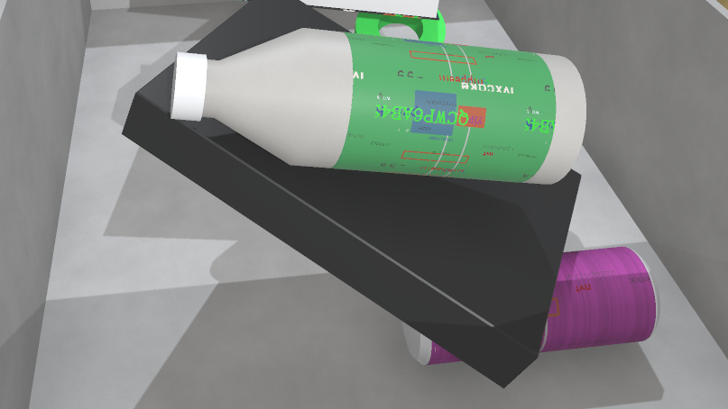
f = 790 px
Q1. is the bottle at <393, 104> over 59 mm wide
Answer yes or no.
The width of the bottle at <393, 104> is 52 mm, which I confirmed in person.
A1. no

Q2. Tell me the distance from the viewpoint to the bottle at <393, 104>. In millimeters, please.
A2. 288 mm

